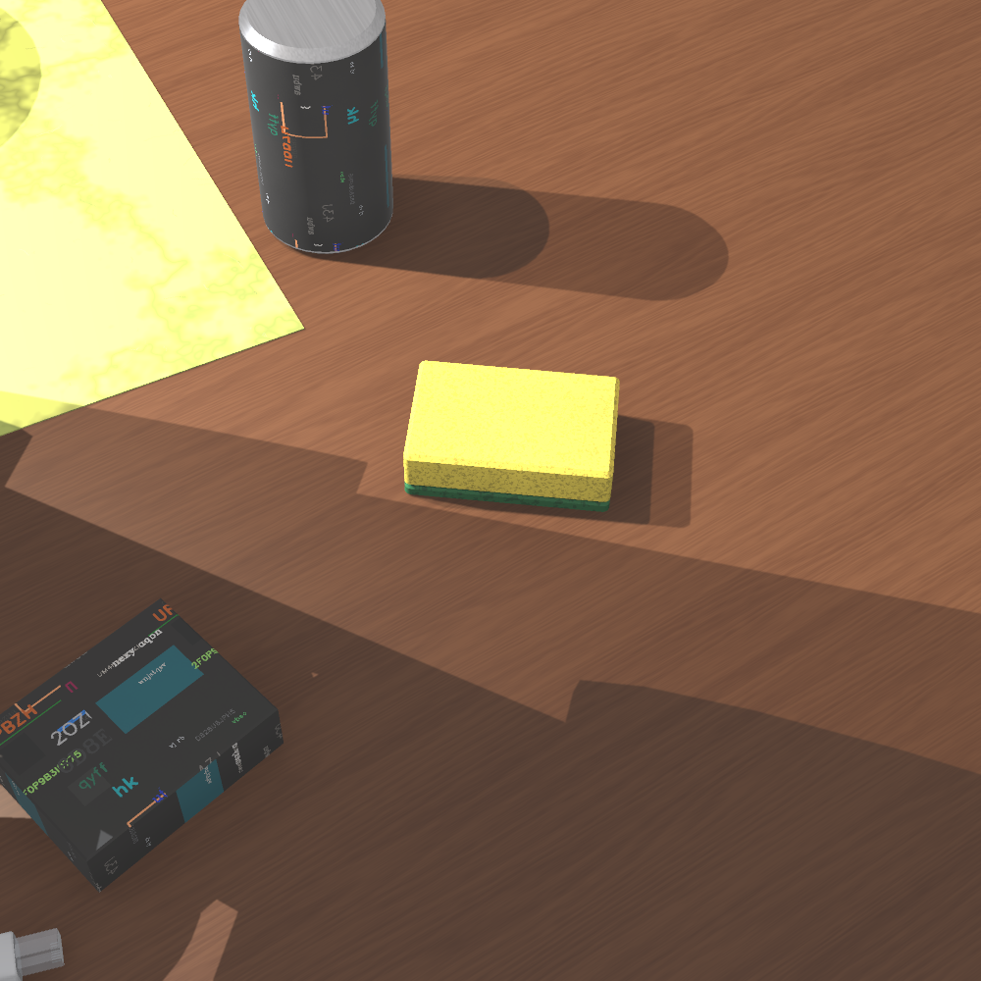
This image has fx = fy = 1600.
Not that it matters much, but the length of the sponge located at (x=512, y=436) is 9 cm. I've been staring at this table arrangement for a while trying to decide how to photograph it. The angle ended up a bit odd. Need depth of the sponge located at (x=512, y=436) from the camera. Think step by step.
Real span ≈ 9.0 cm (as stated)
Endpoints: (408, 426), (614, 444)
Apparent span = √((614 − 408)² + (444 − 426)²) = 207 px
Distance = focal length × real span ÷ apparent span = 1600 × 9.0 ÷ 207 = 69.6 cm
